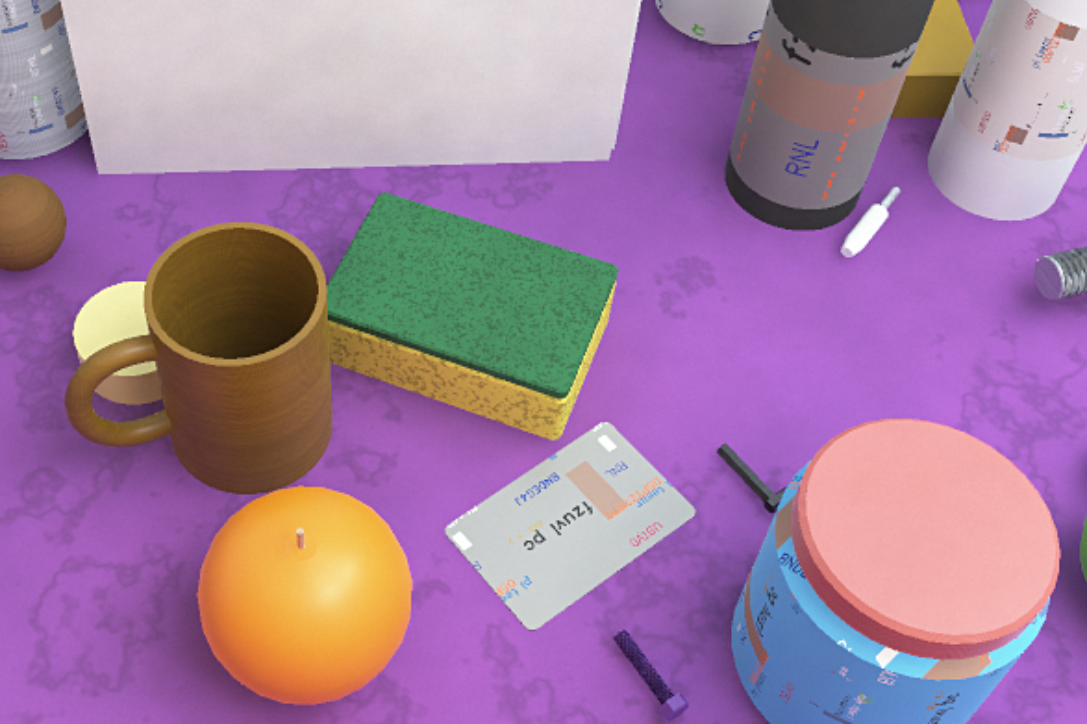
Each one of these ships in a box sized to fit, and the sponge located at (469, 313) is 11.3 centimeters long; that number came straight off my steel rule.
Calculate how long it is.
11.3 centimeters, as you mentioned.
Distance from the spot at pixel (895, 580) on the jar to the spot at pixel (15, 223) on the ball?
Straight line: 38.3 centimeters.
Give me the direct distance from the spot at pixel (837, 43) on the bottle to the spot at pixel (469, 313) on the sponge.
18.5 centimeters
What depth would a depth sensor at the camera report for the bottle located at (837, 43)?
That's 59.2 centimeters.
